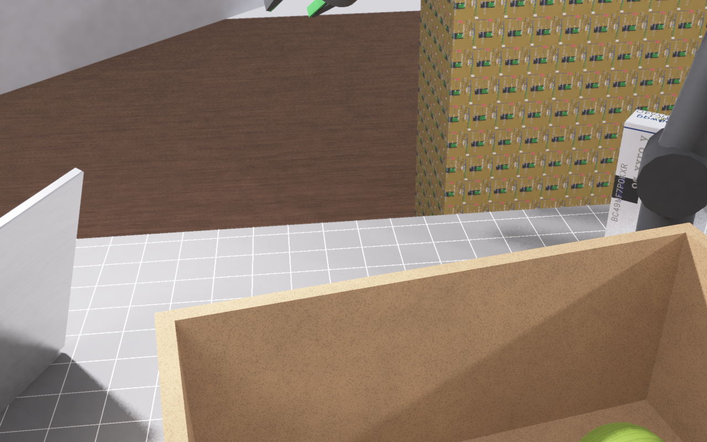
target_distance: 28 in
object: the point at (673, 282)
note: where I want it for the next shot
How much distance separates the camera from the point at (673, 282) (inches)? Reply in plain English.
The distance between the lens and the point at (673, 282) is 23.1 in.
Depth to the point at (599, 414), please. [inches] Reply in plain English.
Along the camera's viewing axis, the point at (599, 414) is 24.9 in out.
